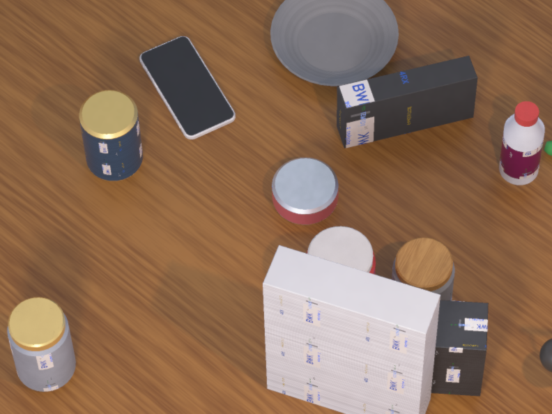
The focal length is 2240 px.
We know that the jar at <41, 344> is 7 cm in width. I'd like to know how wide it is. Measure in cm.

7

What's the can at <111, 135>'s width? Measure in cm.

7

